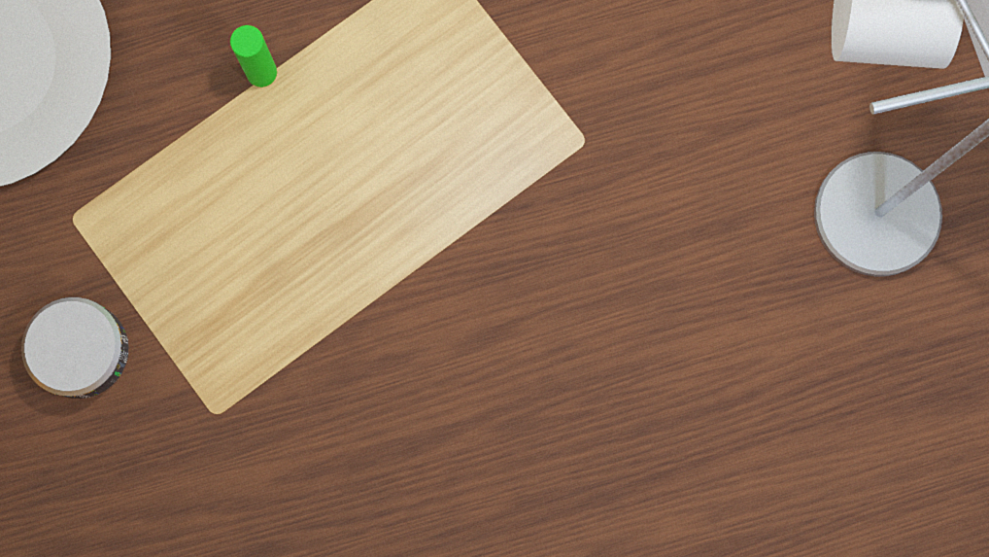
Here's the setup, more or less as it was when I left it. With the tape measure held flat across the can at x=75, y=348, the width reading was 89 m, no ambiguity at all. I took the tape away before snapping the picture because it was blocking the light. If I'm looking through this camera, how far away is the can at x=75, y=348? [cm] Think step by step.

89 m can't be right, so I'll go by the picture.
Physical span: about 8.9 cm
Edges: (25, 331), (125, 364)
Span in pixels = sqrt((125 - 25)^2 + (364 - 331)^2) = 105 px
Focal length: about 1380 px
Depth = focal length * physical span / span in pixels = 1380 * 8.9 / 105 = 117.0 cm
